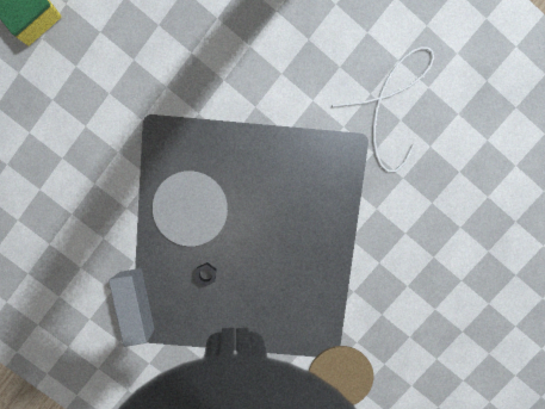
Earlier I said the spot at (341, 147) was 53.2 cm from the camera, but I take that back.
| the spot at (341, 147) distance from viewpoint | 40.9 cm |
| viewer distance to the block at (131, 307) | 33.4 cm |
